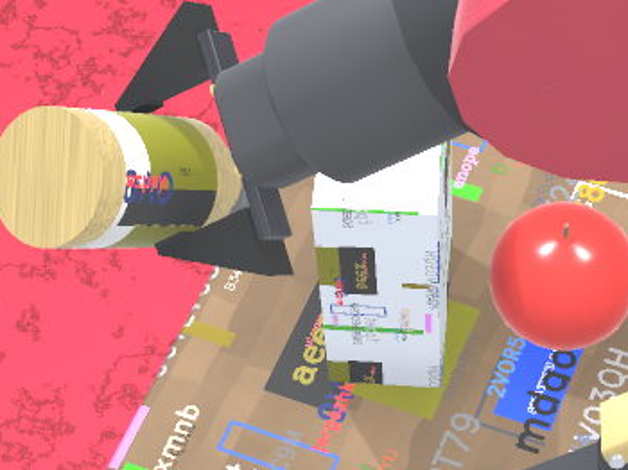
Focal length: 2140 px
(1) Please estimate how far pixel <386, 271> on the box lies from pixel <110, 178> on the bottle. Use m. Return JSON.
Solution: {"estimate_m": 0.275}
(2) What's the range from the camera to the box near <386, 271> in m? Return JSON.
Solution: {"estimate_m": 1.062}
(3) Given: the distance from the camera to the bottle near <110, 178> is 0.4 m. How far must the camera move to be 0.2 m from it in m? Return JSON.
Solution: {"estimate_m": 0.2}
